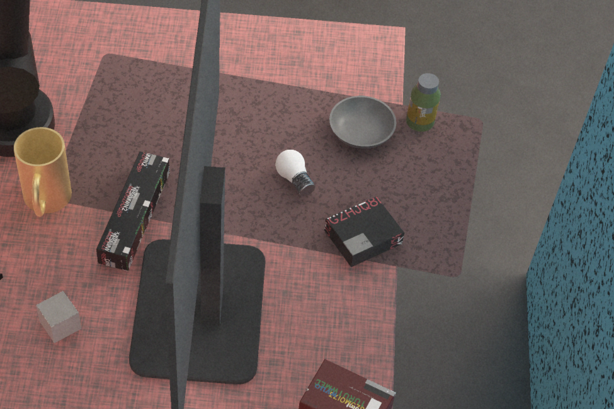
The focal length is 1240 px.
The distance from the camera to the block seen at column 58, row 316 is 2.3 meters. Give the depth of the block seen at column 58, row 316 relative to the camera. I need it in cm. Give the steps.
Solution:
Depth = 230.0 cm, as given
There's nothing to calculate: the depth is 230.0 cm.
